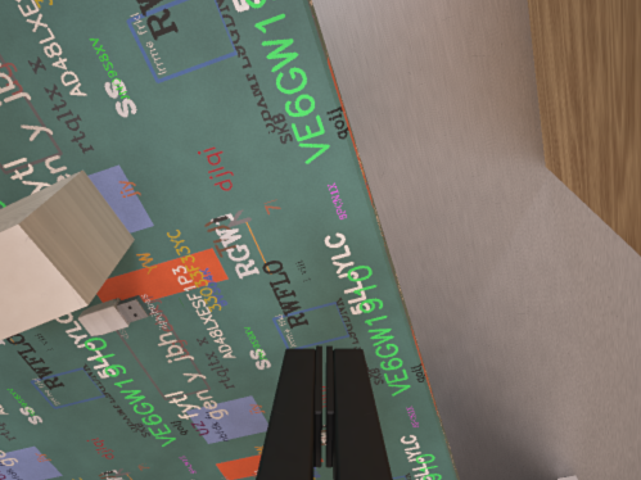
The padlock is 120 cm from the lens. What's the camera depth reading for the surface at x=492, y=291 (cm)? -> 129.6 centimetres
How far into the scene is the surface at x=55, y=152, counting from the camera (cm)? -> 21.5 centimetres
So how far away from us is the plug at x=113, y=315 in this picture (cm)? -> 25 centimetres
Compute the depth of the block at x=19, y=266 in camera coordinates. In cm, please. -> 18.2 centimetres
